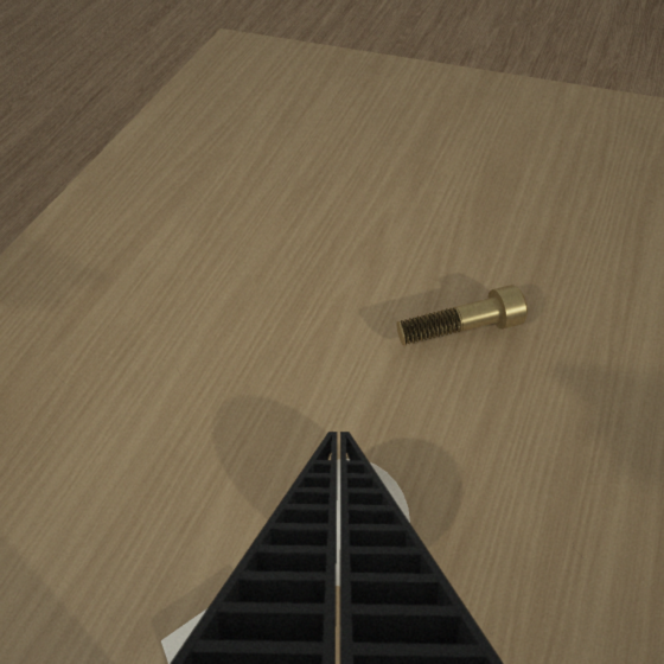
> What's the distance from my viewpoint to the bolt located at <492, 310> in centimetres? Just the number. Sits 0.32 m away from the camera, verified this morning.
32
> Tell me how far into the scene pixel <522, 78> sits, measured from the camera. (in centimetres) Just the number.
47.9
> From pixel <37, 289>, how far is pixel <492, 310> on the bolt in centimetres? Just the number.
41
